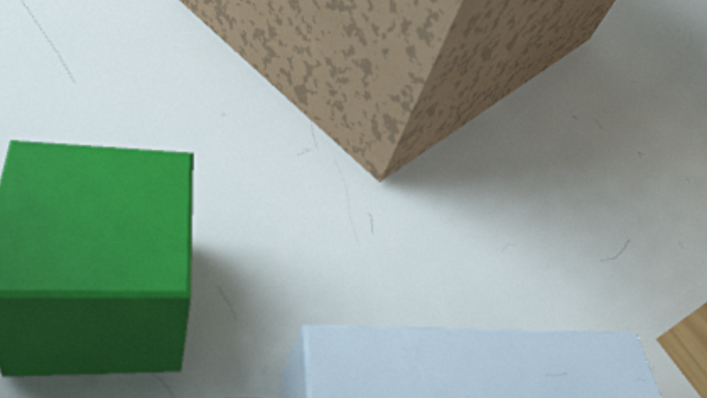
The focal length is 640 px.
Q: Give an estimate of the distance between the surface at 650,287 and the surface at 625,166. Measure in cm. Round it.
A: 5 centimeters.
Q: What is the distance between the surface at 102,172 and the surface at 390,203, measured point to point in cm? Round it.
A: 8 centimeters.
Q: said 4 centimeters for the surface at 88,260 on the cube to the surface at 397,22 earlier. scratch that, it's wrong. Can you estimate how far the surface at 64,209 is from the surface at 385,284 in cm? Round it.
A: 8 centimeters.
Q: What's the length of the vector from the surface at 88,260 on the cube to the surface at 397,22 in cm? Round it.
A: 8 centimeters.
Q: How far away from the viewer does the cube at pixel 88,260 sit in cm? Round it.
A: 11 centimeters.
